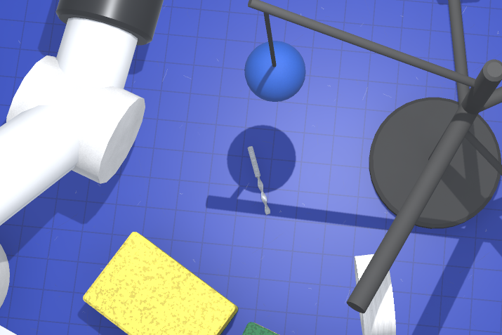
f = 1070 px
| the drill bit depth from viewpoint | 0.872 m. |
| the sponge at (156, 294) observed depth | 0.817 m. |
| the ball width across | 0.039 m. |
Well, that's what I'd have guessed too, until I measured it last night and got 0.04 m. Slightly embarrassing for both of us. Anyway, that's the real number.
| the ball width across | 0.04 m. |
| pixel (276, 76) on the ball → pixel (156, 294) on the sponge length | 0.245 m. |
